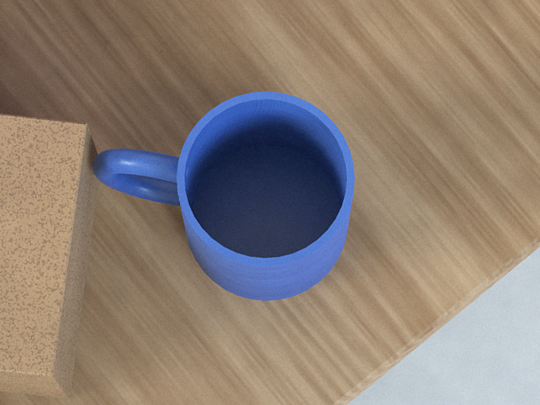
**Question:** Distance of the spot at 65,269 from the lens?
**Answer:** 904 millimetres

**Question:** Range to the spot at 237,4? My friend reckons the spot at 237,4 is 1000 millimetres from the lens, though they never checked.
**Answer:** 1002 millimetres

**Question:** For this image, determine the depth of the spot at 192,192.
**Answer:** 965 millimetres

